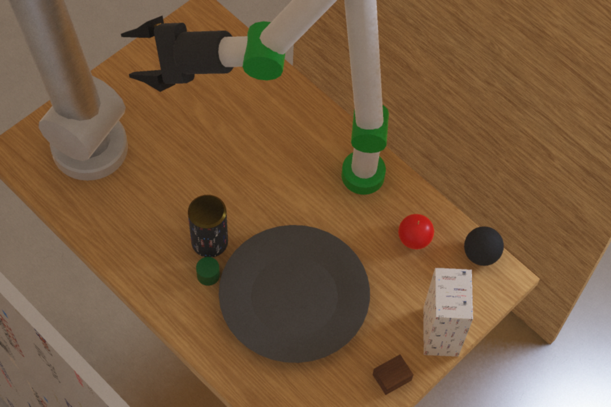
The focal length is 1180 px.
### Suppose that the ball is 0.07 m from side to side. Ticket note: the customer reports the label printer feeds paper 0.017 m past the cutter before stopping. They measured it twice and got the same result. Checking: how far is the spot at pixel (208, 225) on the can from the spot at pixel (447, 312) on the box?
About 0.44 m.

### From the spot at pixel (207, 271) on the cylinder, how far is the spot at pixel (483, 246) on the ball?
About 0.49 m.

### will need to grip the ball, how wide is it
0.07 m.

